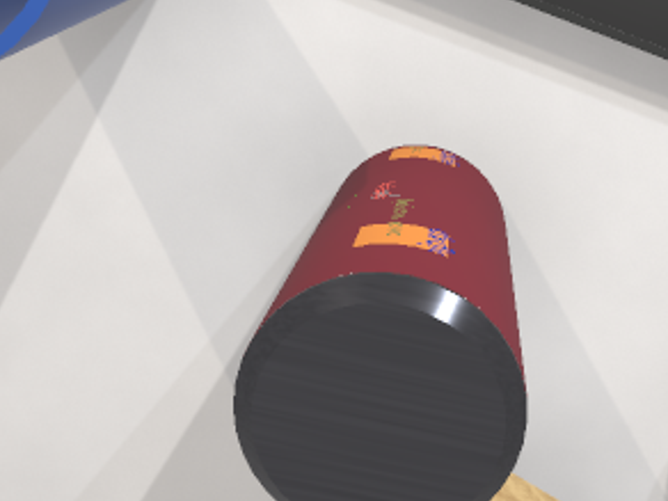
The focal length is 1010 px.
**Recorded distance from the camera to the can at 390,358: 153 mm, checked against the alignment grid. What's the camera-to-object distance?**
153 mm.

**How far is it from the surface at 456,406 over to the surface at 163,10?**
149 mm.

